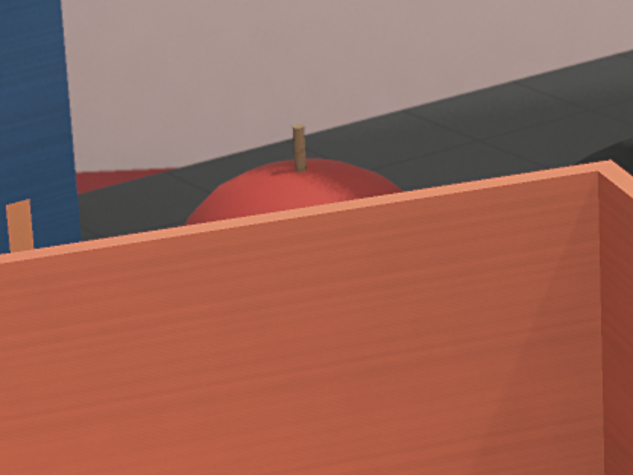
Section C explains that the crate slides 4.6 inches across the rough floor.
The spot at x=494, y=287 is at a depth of 24.6 inches.
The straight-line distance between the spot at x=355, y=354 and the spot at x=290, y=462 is 1 inch.
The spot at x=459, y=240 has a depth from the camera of 24.3 inches.
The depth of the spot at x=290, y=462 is 24.5 inches.
